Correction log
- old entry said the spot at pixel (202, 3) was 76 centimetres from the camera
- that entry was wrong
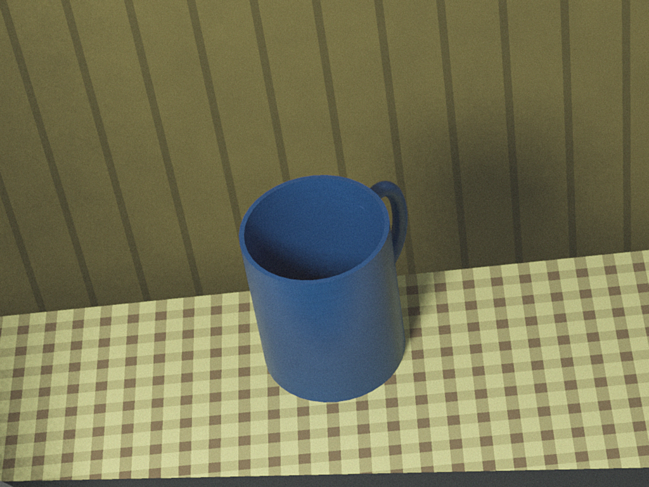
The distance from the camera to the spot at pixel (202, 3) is 151 centimetres.
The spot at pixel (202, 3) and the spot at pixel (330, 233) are 36 centimetres apart.
